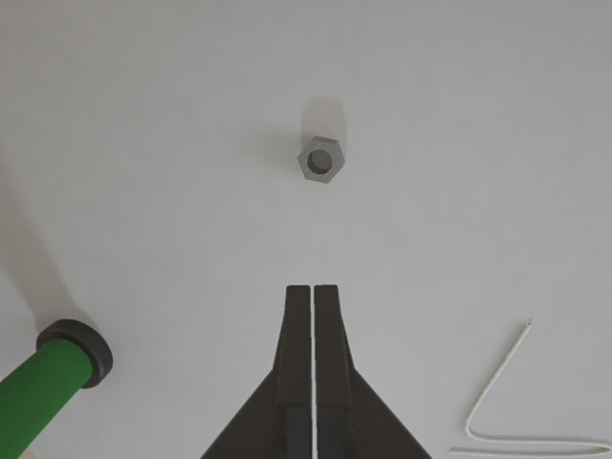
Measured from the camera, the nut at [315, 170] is 33 cm away.
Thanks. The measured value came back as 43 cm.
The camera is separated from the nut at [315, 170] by 43 cm.
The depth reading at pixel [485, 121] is 39 cm.
